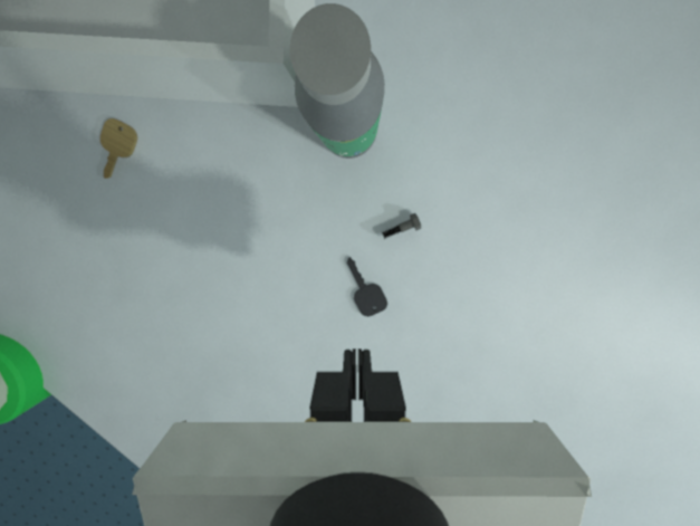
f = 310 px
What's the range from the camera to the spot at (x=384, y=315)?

Approximately 28.2 centimetres

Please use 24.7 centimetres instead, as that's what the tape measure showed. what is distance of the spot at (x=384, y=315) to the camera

24.7 centimetres

